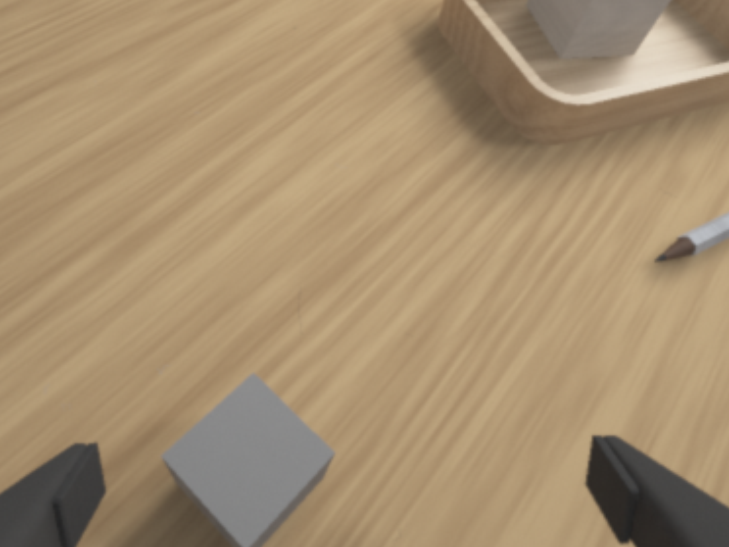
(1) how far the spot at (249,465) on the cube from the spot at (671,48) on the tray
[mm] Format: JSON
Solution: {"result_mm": 264}
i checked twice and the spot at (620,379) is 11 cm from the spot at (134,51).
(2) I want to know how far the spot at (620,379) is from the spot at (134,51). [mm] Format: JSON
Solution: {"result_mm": 110}
